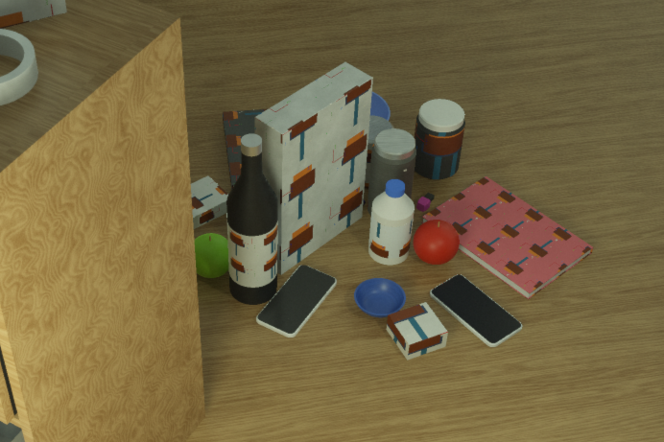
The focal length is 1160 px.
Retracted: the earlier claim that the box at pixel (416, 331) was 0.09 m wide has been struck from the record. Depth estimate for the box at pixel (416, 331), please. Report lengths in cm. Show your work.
Real span ≈ 7.7 cm
Endpoints: (393, 339), (441, 322)
Apparent span = √((441 - 393)² + (339 - 322)²) = 51 px
Distance = focal length × real span / apparent span = 1160 × 7.7 / 51 = 175.1 cm
